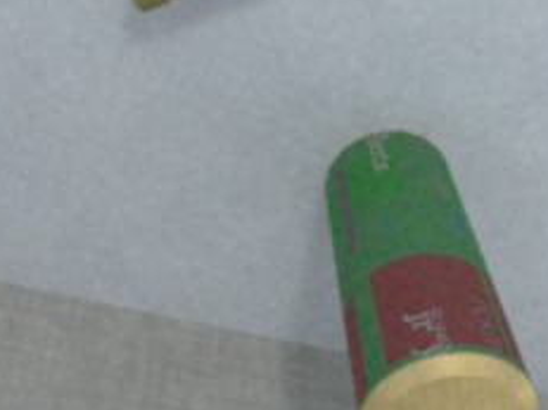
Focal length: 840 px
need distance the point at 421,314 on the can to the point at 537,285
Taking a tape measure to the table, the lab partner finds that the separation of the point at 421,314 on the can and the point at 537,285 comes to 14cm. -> 14cm
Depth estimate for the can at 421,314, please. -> 21.2cm
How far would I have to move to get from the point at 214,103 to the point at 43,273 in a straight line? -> 9.8cm
